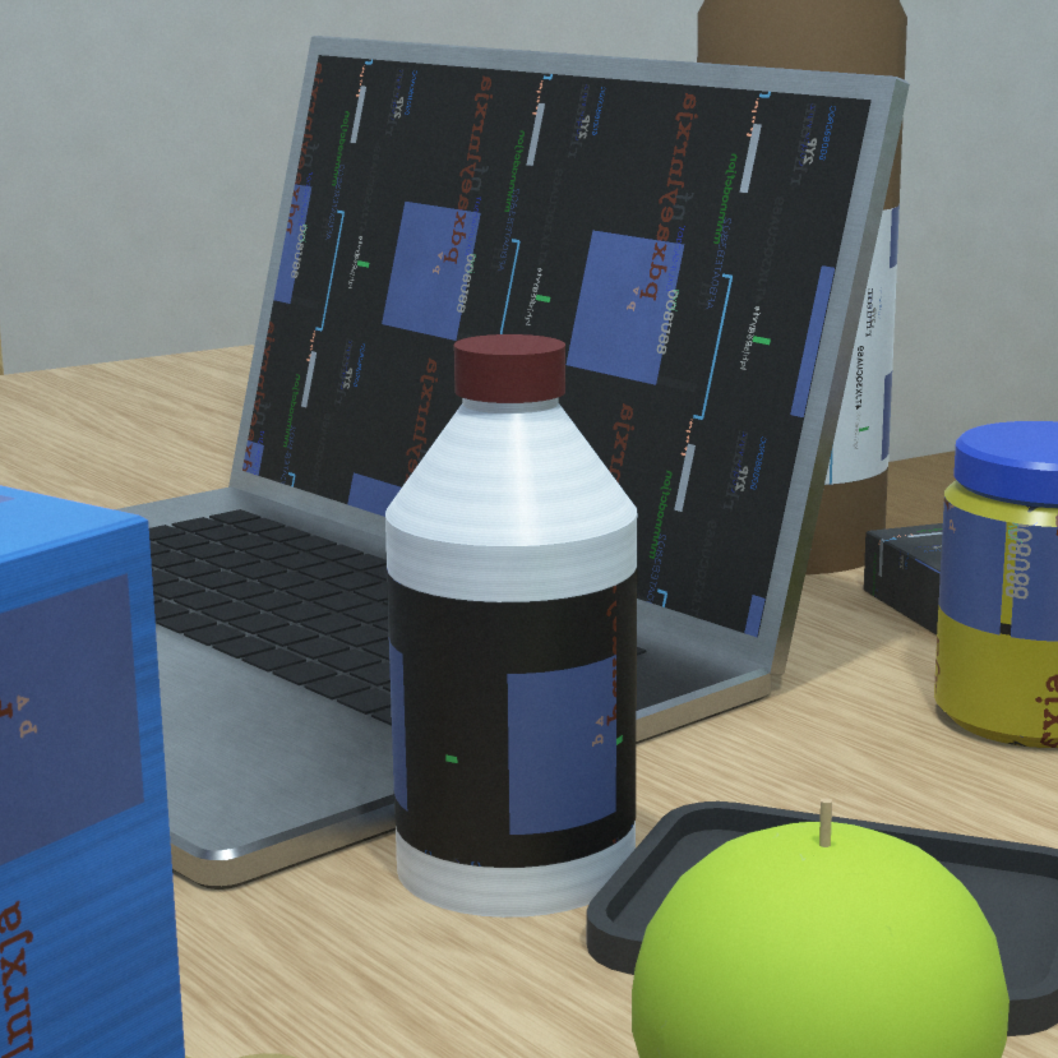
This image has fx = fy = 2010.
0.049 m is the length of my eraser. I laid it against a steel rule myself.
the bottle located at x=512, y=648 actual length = 0.16 m.
